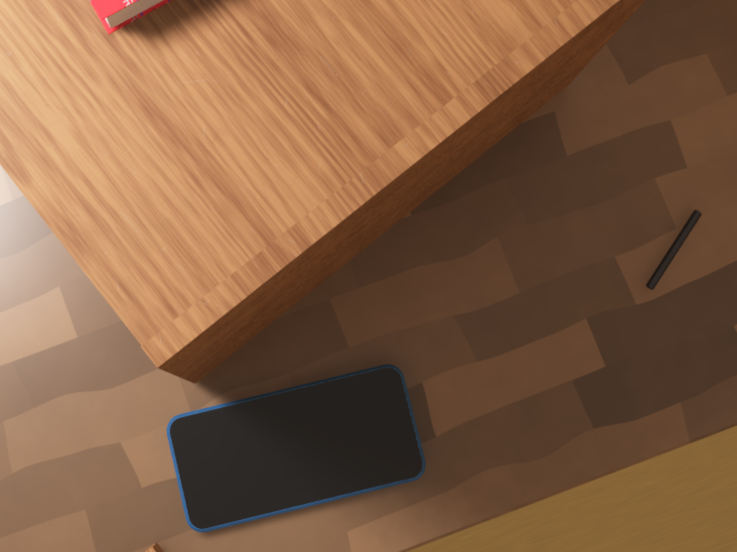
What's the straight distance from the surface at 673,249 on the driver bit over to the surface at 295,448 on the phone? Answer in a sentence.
I get 26 cm.
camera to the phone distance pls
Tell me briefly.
83.5 cm or so.
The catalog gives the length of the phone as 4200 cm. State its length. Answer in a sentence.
It looks closer to 14.5 cm, so I'd double-check that 4200 cm.
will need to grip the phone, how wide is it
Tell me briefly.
7 cm wide.
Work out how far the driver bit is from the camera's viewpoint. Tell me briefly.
Approximately 85.7 cm.
